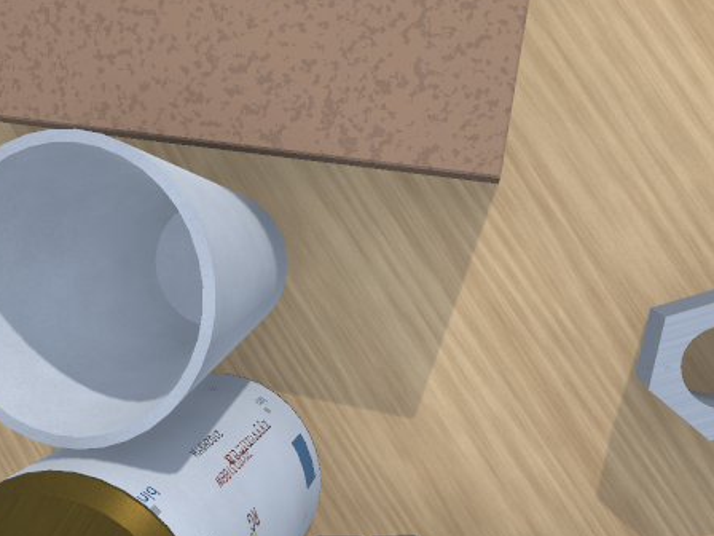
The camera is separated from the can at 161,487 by 164 millimetres.
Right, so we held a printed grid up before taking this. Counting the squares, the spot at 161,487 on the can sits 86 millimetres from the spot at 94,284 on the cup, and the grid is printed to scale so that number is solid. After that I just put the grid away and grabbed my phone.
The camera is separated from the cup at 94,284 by 225 millimetres.
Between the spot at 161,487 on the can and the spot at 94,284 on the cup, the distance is 86 millimetres.
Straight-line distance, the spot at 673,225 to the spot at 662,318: 33 millimetres.
